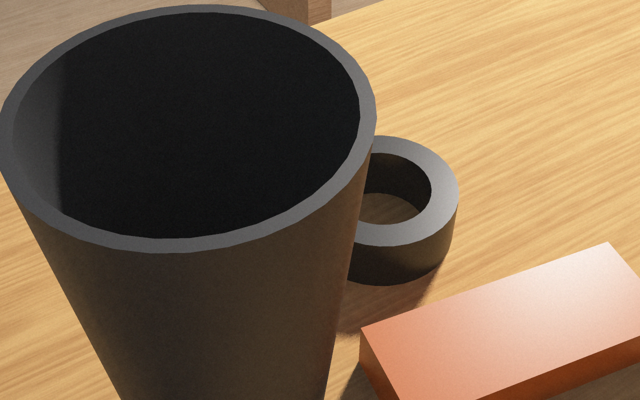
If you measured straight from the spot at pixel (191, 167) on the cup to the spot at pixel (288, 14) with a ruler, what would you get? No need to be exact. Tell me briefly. About 62 inches apart.
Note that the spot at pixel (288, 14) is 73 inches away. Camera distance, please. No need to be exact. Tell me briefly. 73 inches.
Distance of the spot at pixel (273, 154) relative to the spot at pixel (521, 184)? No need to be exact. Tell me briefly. It comes to 5 inches.
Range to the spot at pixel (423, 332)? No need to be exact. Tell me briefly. That's 10 inches.
